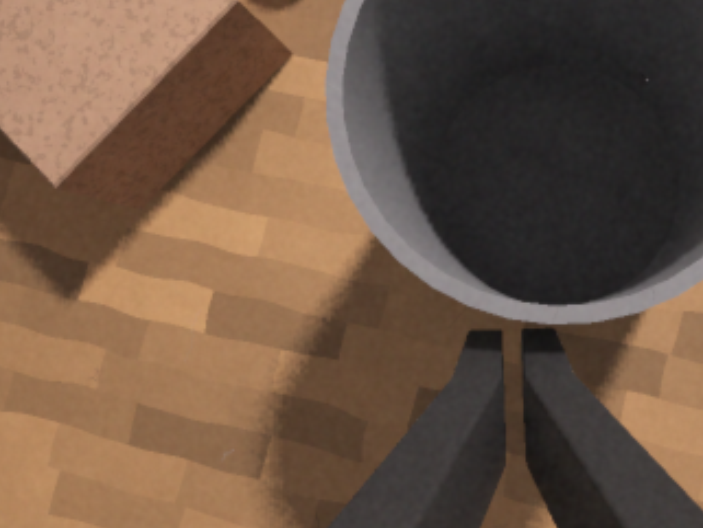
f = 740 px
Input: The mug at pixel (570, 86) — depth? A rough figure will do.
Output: 0.22 metres.
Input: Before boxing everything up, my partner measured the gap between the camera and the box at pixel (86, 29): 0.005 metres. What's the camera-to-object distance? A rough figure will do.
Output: It looks closer to 0.21 metres, so I'd double-check that 0.005 metres.
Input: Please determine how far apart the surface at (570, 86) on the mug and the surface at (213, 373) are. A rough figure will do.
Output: 0.14 metres.
